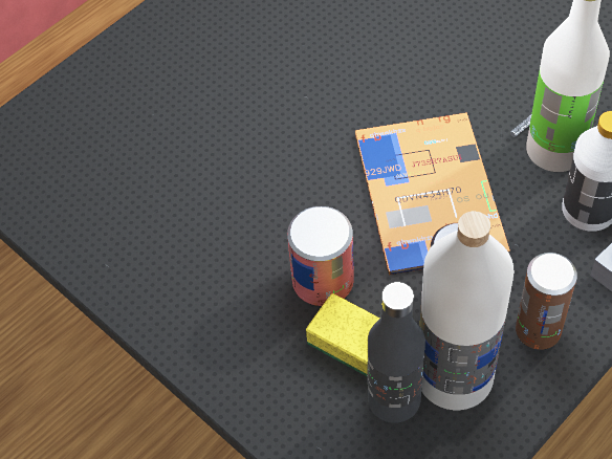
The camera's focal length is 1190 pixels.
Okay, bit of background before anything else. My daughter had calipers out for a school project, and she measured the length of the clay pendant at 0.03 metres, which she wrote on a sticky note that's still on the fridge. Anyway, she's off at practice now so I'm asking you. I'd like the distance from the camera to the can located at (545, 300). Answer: 1.27 metres
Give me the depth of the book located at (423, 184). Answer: 1.49 metres
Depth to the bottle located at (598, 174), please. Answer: 1.36 metres
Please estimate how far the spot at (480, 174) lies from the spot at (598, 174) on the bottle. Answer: 0.18 metres
